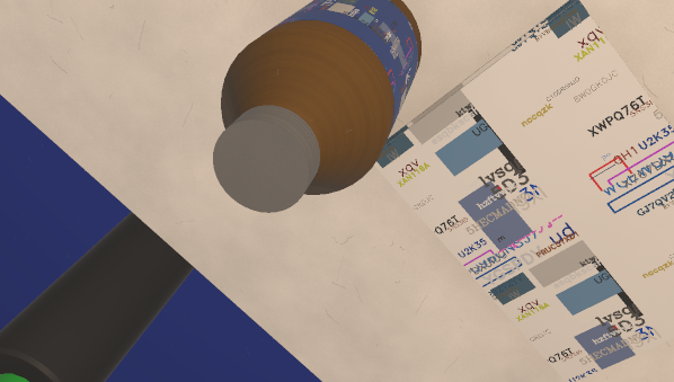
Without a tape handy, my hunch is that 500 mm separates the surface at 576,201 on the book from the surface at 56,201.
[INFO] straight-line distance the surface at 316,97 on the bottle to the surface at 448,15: 127 mm.
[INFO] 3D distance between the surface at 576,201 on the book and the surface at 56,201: 1299 mm.
